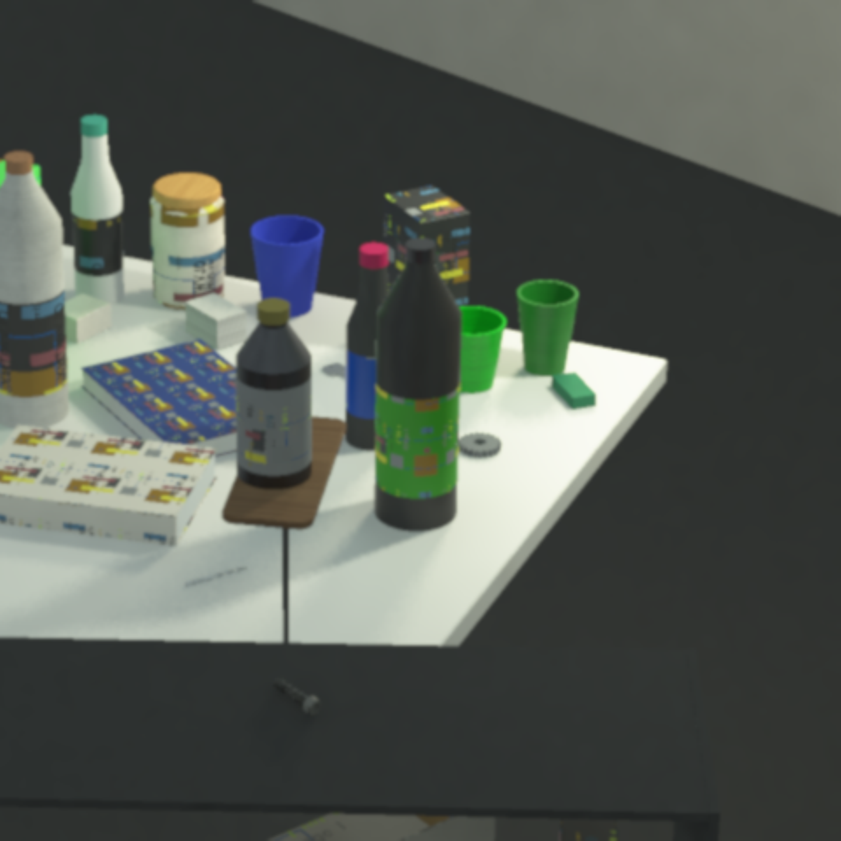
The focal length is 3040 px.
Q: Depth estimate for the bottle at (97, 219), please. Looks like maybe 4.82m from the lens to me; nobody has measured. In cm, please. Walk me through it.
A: Physical size ≈ 22.7 cm
Edge pixels: (94, 116), (99, 298)
Size in the image = √((99 − 94)² + (298 − 116)²) = 182 px
Depth = focal length × physical size / size in the image = 3040 × 22.7 / 182 = 379.2 cm
